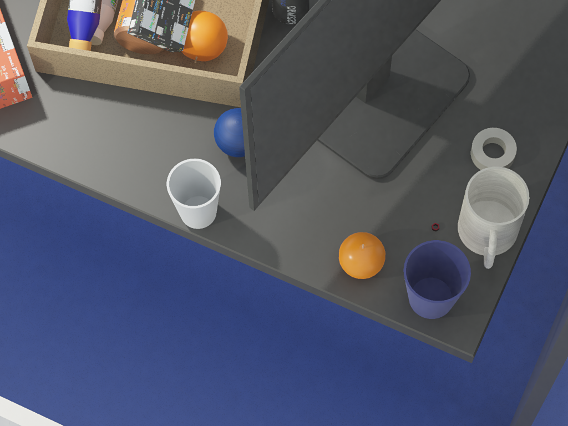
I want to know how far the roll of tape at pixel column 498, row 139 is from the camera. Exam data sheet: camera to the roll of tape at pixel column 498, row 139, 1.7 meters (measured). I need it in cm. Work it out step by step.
Distance from the camera ≈ 170.0 cm (given)
So the depth is 170.0 cm.
